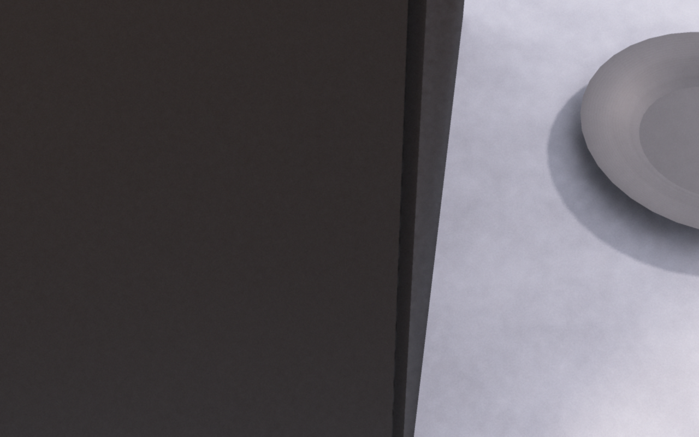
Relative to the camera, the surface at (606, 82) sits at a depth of 65.1 cm.
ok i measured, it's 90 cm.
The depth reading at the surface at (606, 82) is 90 cm.
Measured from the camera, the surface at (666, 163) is 86.7 cm away.
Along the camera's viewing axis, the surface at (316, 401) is 51.4 cm out.
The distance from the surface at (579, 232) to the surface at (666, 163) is 8.9 cm.
